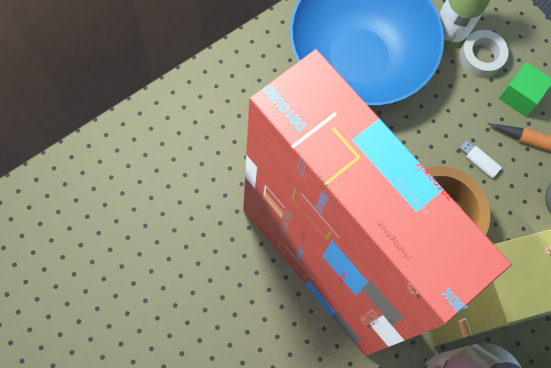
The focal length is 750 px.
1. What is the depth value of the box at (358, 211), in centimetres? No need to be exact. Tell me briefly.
Depth: 49 cm.
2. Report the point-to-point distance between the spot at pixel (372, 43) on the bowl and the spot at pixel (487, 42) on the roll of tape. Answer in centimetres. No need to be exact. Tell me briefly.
Around 13 cm.
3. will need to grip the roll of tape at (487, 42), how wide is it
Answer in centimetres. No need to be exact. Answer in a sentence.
My estimate is 5 cm.
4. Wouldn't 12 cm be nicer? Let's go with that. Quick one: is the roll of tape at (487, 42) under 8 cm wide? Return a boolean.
true
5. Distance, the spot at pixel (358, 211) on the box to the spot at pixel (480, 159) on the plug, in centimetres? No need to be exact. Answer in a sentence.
They're about 38 cm apart.
